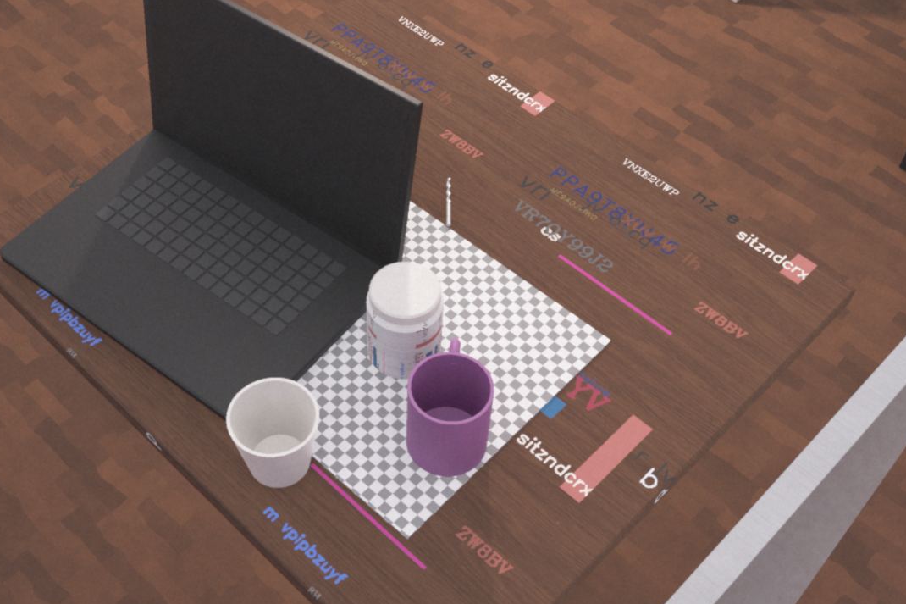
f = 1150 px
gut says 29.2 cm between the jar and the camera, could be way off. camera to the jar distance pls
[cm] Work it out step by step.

Actual span ≈ 11.6 cm
Opposite edges: (405, 262), (405, 379)
Span in pixels = 379 - 262 = 117 px
Distance = focal length · actual span / span in pixels = 1150 · 11.6 / 117 = 114.0 cm
